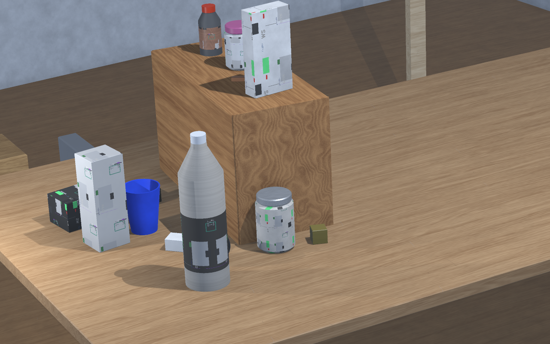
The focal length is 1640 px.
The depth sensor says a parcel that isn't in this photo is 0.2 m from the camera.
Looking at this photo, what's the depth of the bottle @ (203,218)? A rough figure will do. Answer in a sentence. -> The bottle @ (203,218) sits about 3.1 m away.
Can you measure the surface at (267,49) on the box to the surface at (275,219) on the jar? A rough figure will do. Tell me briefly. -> About 0.3 m, straight-line.
